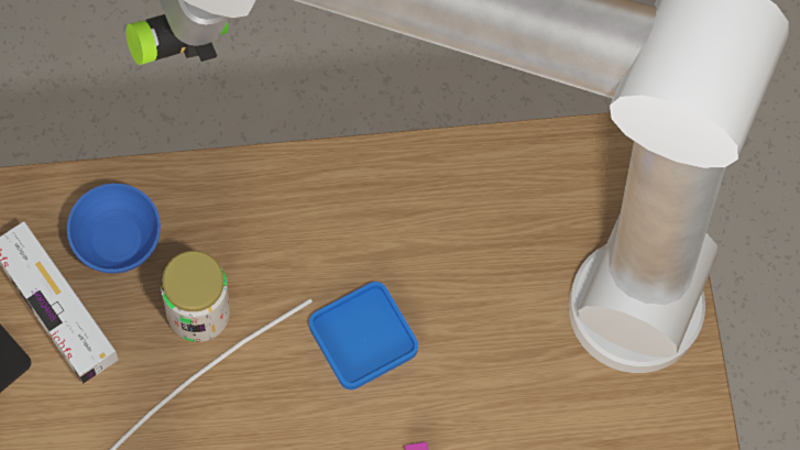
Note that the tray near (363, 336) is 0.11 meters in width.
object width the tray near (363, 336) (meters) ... 0.11
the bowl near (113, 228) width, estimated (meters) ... 0.12
